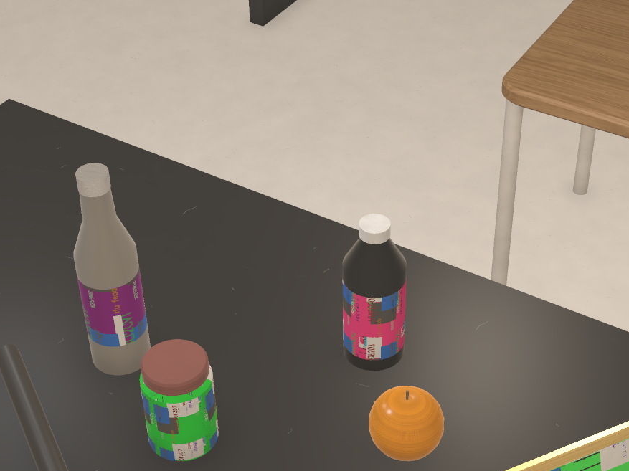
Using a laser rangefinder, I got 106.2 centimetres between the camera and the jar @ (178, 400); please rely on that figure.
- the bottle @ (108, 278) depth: 112.2 centimetres
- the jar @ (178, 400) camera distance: 106.2 centimetres
